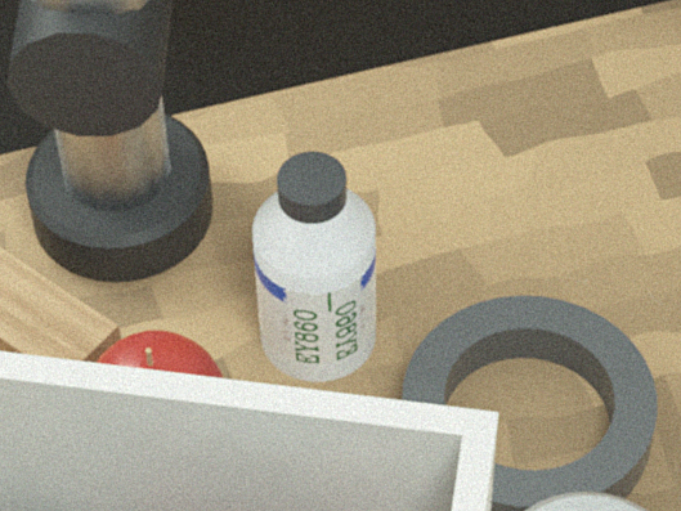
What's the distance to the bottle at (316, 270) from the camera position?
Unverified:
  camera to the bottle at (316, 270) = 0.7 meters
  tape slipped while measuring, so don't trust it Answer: 0.928 meters.
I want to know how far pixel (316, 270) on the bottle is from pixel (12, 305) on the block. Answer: 0.156 meters.
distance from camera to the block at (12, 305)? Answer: 0.991 meters.
